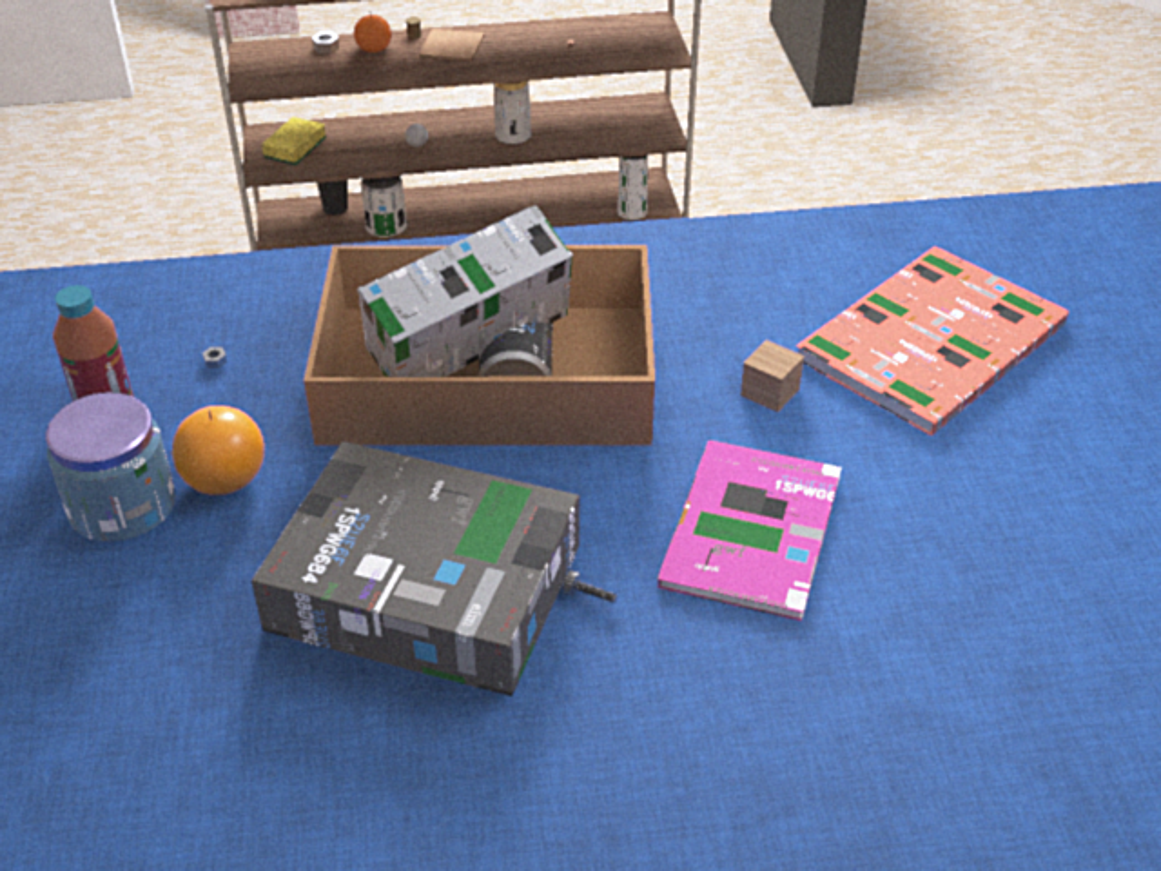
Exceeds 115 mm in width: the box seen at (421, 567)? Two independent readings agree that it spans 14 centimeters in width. Yep.
